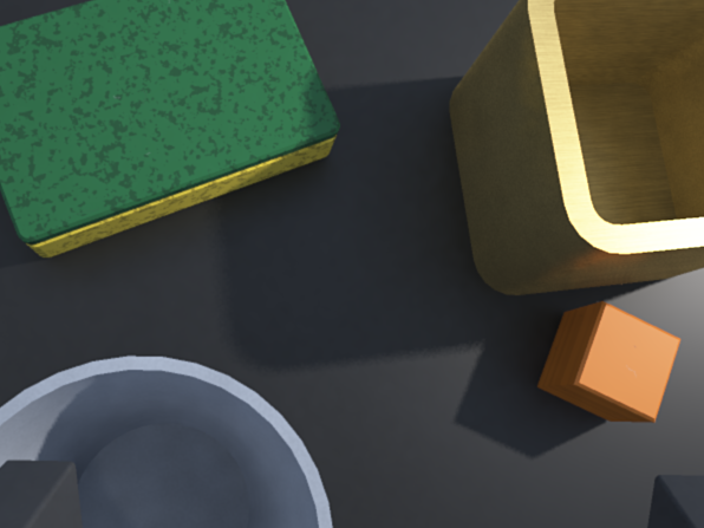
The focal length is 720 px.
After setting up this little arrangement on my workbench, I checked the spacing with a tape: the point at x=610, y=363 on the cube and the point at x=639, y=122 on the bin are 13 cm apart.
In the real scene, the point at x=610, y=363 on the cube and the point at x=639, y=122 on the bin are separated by 13 cm, point to point.
